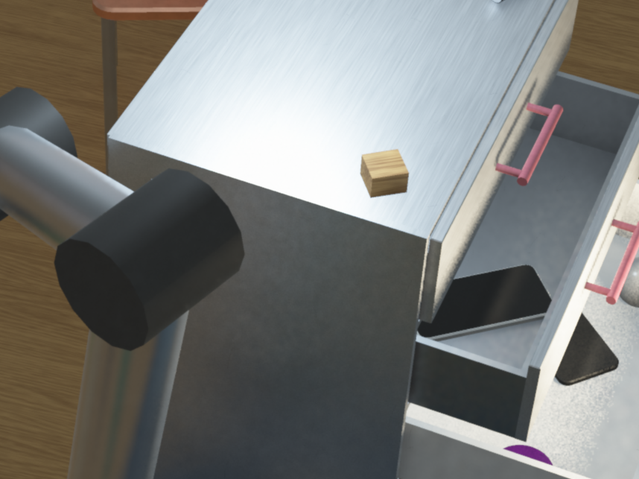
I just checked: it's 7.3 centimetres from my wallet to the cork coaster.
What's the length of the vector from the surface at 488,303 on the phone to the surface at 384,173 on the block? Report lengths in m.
Approx. 0.3 m.
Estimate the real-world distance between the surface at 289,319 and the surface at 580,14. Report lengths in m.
Approx. 2.75 m.
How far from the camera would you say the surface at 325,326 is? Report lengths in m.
Approx. 1.85 m.
